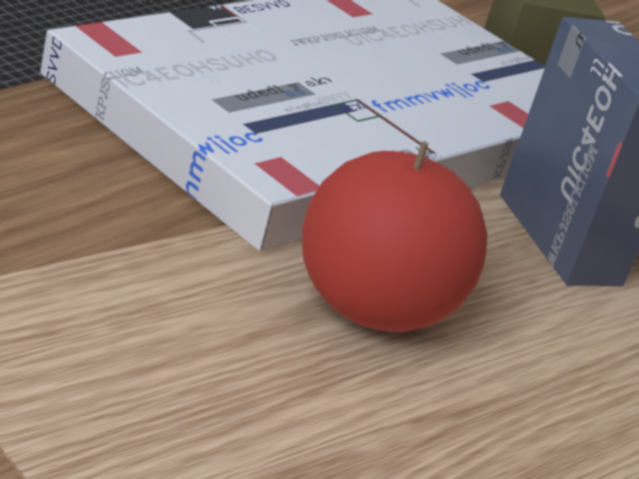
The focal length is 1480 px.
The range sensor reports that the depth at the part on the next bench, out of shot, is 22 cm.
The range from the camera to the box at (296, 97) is 62.8 cm.
